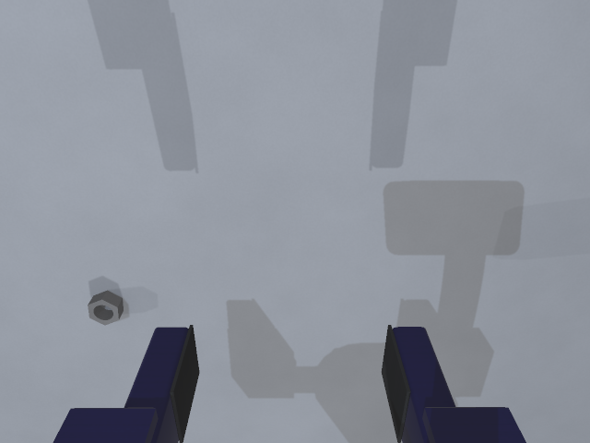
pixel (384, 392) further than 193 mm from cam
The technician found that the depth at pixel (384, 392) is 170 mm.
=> no
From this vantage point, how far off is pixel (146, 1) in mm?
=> 103 mm
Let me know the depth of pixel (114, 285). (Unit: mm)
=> 143 mm
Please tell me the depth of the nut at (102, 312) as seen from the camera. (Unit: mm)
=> 146 mm
